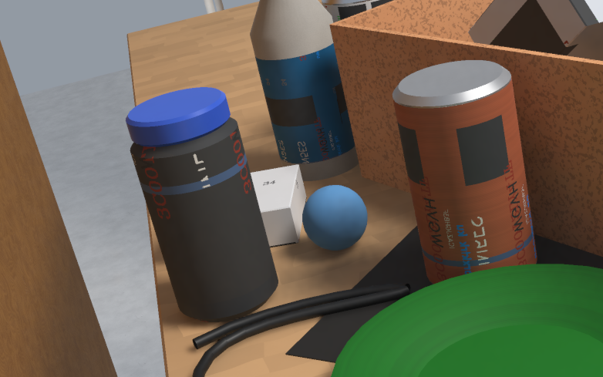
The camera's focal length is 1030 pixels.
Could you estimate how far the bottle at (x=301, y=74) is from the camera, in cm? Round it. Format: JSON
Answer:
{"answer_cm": 77}
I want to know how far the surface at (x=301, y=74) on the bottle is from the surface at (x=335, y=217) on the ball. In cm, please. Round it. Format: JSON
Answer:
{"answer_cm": 15}
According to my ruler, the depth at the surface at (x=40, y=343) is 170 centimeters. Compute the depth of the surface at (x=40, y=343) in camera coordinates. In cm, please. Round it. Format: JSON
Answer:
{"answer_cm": 170}
